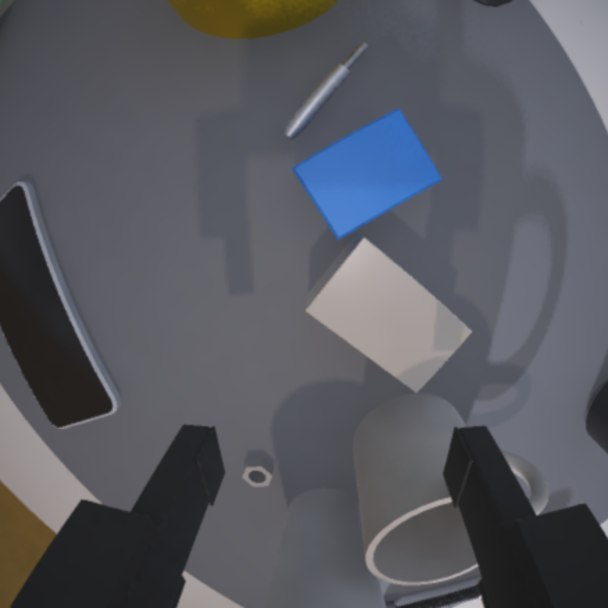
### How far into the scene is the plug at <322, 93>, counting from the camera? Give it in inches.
5

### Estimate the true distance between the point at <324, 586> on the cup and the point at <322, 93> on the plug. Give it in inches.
8.5

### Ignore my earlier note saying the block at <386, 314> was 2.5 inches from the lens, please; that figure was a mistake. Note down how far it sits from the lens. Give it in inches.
5.1

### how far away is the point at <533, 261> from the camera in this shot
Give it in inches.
5.8

